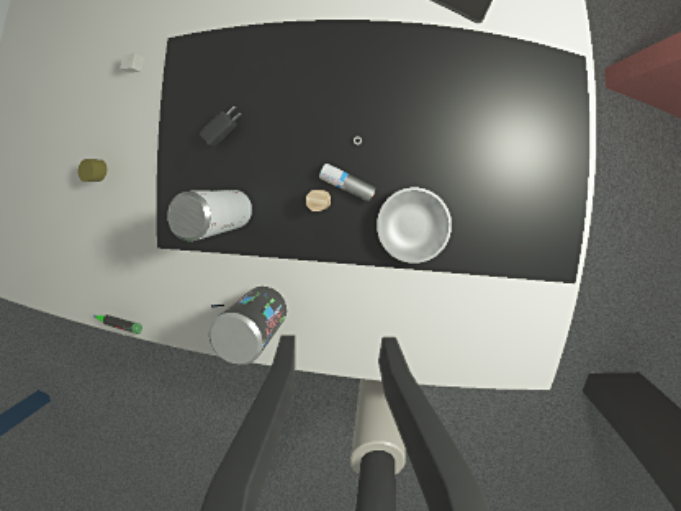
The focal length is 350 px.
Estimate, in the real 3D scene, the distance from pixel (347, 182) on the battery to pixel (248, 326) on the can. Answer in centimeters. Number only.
20.8
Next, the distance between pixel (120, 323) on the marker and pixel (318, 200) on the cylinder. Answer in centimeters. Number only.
40
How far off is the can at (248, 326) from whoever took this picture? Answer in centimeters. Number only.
37
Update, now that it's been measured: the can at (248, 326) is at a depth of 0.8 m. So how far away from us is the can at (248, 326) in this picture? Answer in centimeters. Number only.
80
